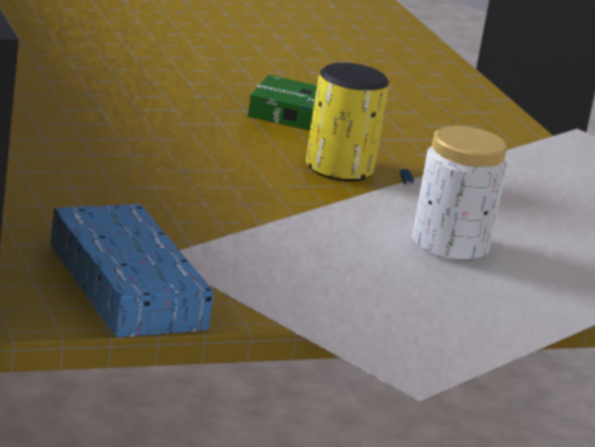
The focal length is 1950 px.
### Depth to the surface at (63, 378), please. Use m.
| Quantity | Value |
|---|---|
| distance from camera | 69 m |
About 3.13 m, going by the photo. Is 69 m a typo?

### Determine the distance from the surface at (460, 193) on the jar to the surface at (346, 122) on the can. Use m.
about 0.2 m

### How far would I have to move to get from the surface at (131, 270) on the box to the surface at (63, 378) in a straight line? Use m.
about 1.45 m

